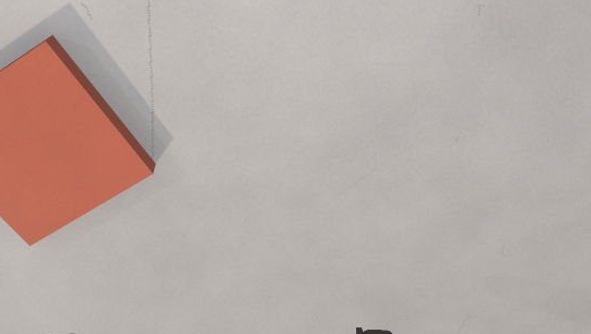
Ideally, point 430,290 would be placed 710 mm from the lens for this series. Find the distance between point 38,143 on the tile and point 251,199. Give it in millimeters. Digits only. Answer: 63
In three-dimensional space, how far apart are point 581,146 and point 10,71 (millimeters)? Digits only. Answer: 165
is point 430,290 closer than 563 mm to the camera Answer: yep
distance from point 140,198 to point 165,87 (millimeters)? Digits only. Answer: 37
